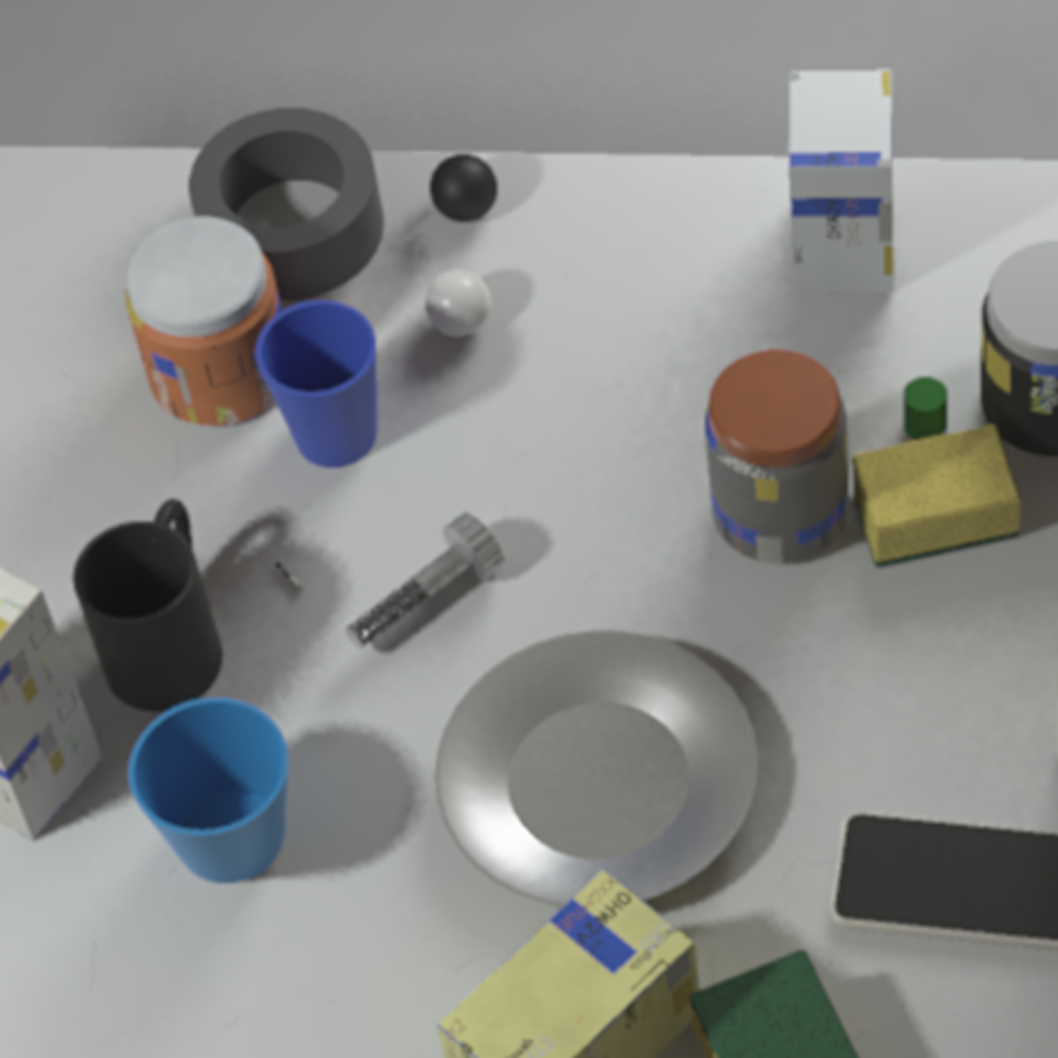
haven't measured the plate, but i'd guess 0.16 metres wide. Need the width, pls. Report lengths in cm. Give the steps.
Distance from the camera ≈ 207.3 cm
Edge pixels: (437, 779), (755, 753)
Size in the image = √((755 − 437)² + (779 − 753)²) = 319 px
Focal length ≈ 3750 px
Real size = distance from the camera × size in the image ÷ focal length = 207.3 × 319 ÷ 3750 = 17.6 cm
